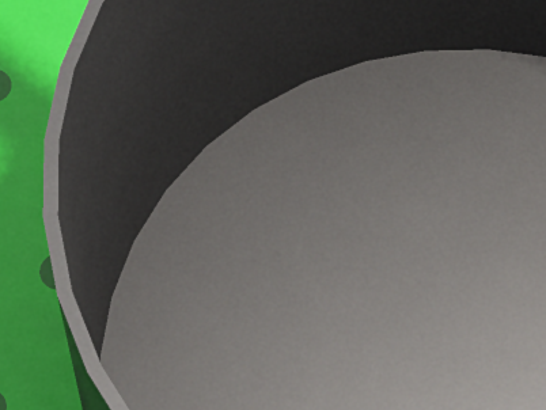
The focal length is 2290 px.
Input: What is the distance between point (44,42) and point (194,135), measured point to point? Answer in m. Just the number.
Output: 0.057
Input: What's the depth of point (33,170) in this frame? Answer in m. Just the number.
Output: 0.59
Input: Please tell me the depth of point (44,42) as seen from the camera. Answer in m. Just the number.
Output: 0.607
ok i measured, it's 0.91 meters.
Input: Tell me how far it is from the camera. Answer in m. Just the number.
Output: 0.91
